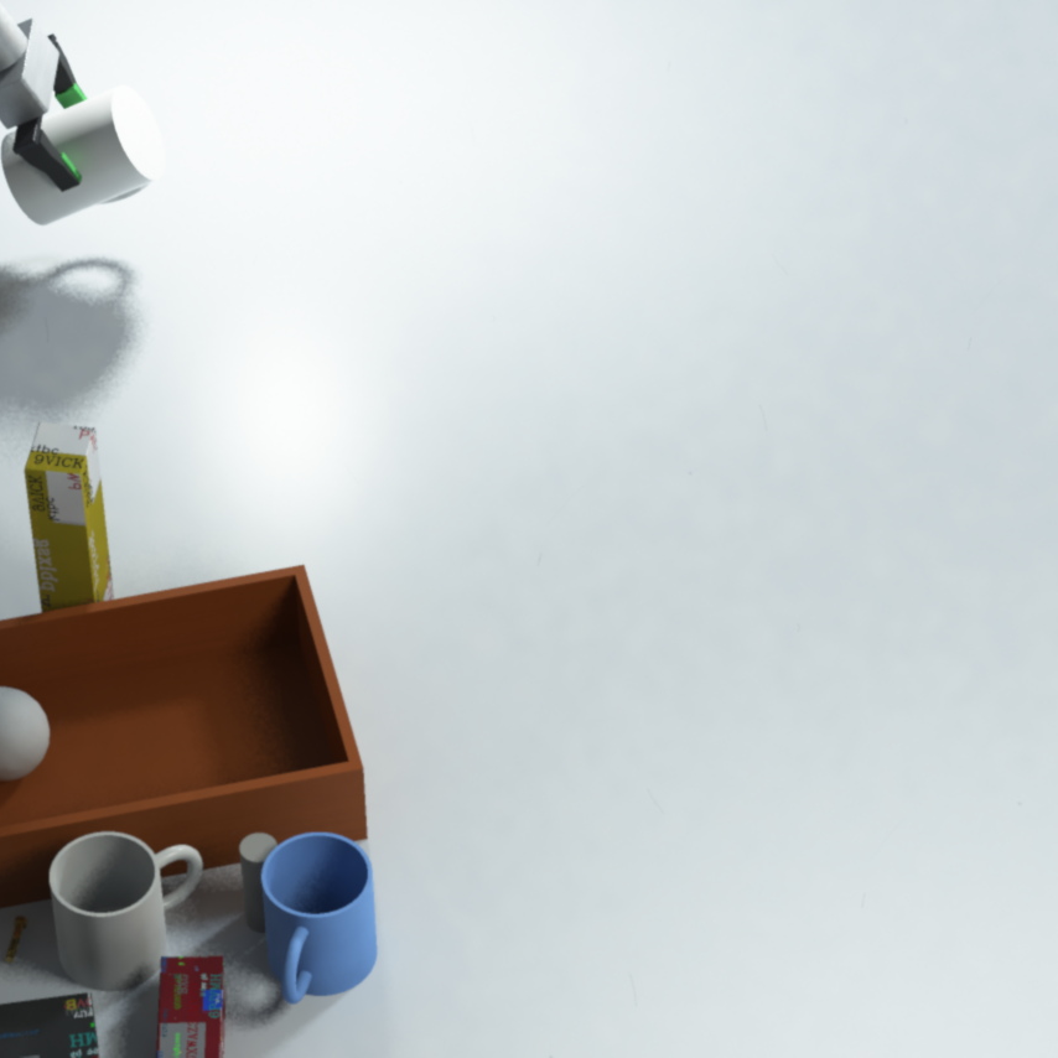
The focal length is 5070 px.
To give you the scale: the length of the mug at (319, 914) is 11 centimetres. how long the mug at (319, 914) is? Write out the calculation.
True size ≈ 11.0 cm (given)
So the length is 11.0 cm.
